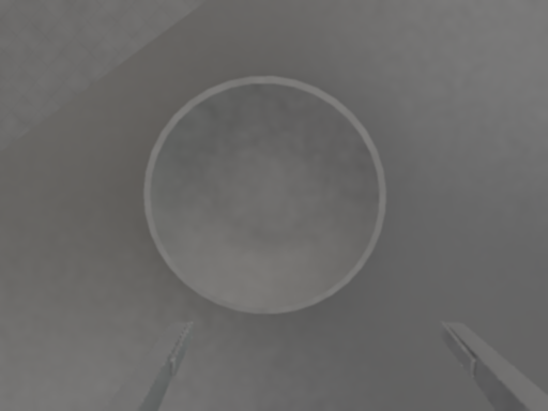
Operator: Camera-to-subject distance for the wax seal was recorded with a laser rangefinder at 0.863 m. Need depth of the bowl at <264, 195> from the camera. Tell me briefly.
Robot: Close to 0.216 m.
